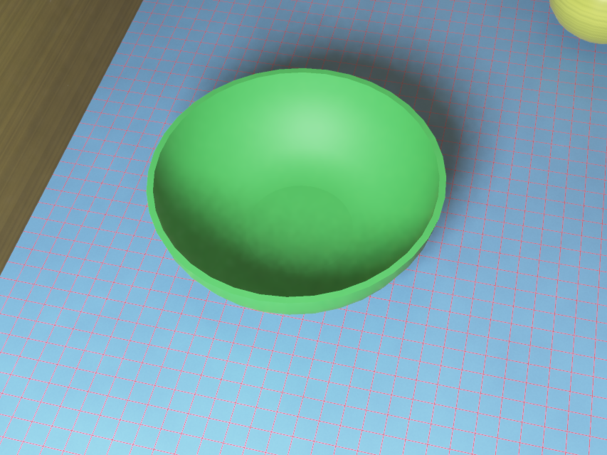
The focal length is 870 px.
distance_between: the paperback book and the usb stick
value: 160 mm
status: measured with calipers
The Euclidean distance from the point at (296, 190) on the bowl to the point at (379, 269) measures 69 mm.
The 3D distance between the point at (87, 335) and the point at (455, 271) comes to 176 mm.
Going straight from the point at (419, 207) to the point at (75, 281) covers 169 mm.
